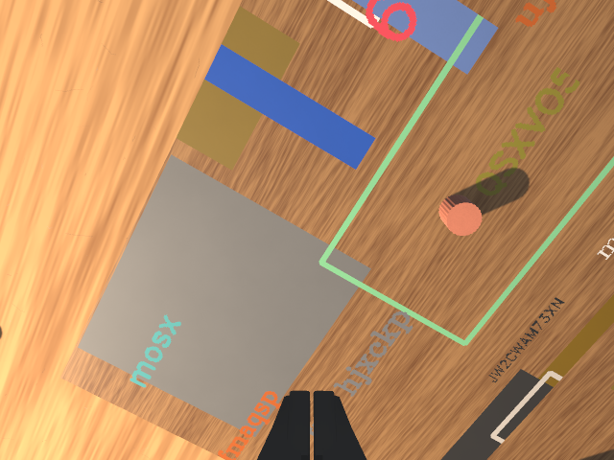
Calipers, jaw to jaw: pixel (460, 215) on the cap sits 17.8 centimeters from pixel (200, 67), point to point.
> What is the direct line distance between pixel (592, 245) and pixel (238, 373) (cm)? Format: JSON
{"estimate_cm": 25.6}
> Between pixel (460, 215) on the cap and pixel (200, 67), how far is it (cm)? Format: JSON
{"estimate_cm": 17.8}
